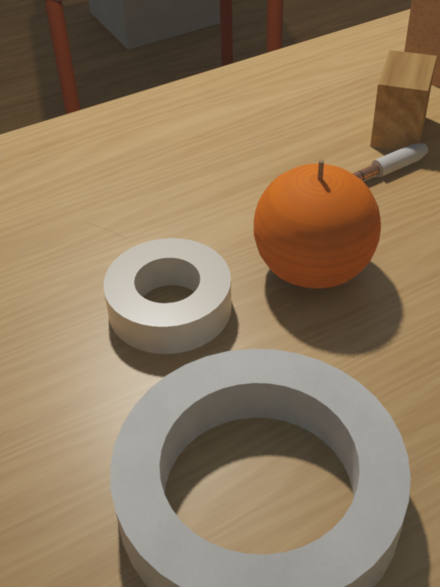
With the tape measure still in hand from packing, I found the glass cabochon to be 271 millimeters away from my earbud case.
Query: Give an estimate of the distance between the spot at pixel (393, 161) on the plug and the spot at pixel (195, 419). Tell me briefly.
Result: I get 215 millimeters.
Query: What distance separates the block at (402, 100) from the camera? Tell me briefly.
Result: Depth: 461 millimeters.
